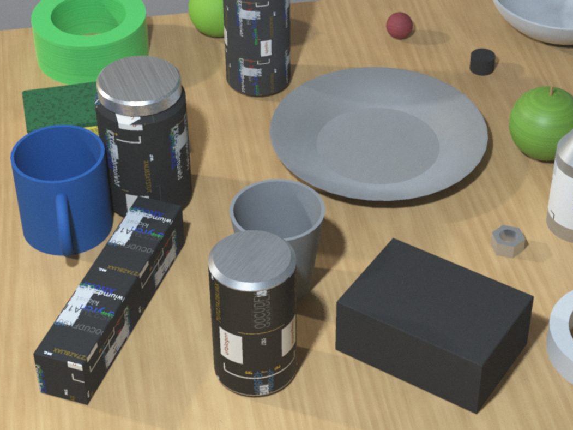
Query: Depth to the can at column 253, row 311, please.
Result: about 41.7 inches
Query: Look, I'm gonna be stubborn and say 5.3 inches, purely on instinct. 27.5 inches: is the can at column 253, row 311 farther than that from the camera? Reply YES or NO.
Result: YES
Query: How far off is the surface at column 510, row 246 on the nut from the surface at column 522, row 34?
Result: about 13.8 inches
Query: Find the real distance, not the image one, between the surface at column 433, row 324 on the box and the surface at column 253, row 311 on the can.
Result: about 5.7 inches
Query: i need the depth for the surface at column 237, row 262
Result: about 41.8 inches
